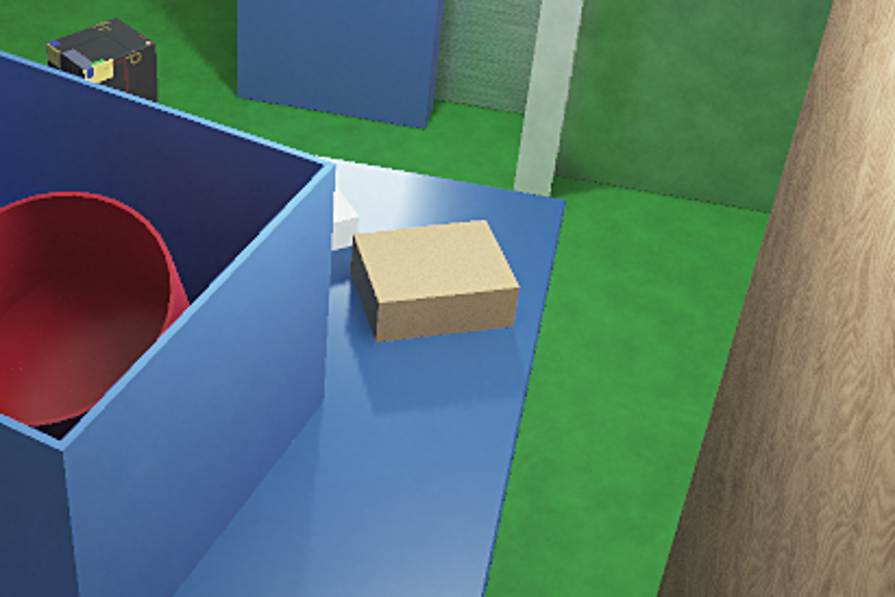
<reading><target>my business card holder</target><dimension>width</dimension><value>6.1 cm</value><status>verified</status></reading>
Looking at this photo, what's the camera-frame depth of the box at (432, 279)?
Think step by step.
Real size ≈ 12.4 cm
Edge pixels: (357, 289), (511, 271)
Size in the image = √((511 − 357)² + (289 − 271)²) = 155 px
Focal length ≈ 1380 px
Depth = focal length × real size ÷ size in the image = 1380 × 12.4 ÷ 155 = 110.4 cm
